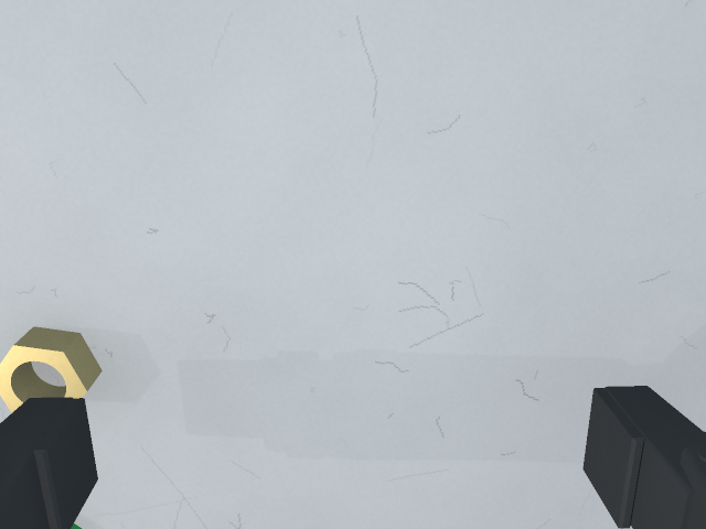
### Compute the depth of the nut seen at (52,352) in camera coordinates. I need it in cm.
Somewhere near 11.6cm.

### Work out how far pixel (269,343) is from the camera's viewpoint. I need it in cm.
Pixel (269,343) sits about 12.6cm away.

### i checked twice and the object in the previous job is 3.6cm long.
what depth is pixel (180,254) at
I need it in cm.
Roughly 11.9cm.

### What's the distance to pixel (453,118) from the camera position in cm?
About 11.2cm.

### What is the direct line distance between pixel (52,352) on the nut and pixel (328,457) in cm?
roughly 6.1cm

